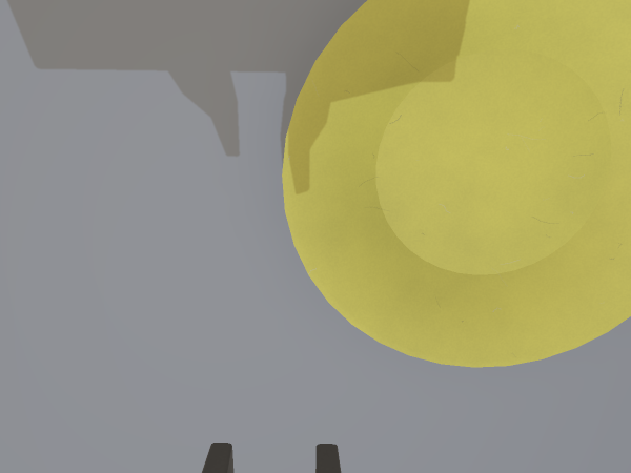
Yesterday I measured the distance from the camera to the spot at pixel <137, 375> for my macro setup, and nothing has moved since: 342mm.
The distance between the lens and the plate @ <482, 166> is 287mm.
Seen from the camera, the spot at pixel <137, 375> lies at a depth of 342mm.
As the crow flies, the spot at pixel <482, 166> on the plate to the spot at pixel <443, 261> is 52mm.
